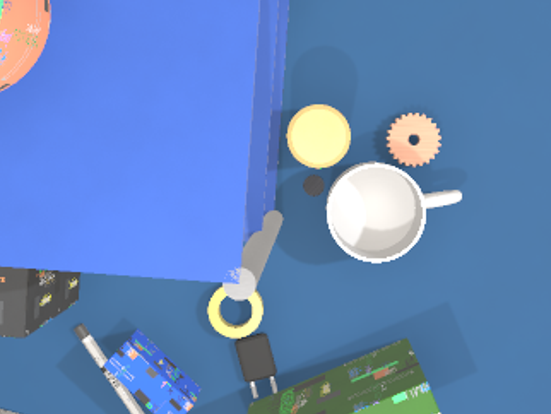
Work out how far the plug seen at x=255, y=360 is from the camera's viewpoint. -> 45.8 inches from the camera.
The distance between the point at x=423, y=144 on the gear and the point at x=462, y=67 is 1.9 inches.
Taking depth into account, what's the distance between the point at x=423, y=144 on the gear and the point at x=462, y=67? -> That's given as 1.9 inches.
